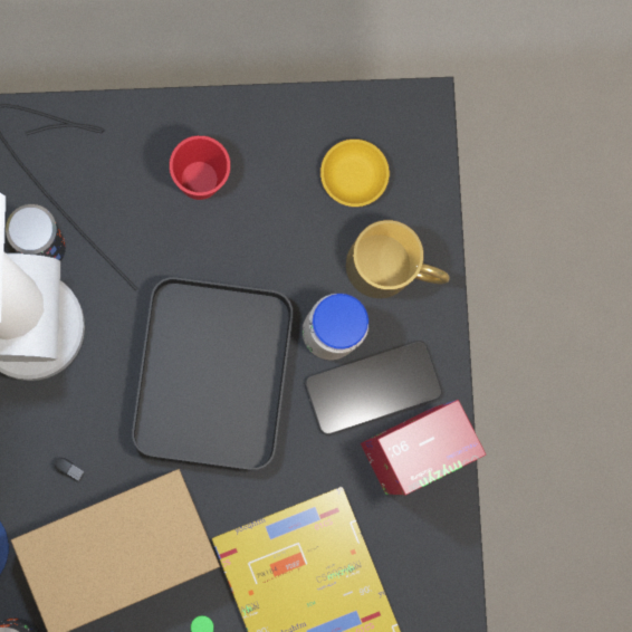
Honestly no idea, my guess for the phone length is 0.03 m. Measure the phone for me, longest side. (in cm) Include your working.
Depth ≈ 172.1 cm
Endpoints: (312, 407), (434, 367)
Apparent size = √((434 - 312)² + (407 - 367)²) = 128 px
Focal length ≈ 1550 px
True size = depth × apparent size / focal length = 172.1 × 128 / 1550 = 14.2 cm
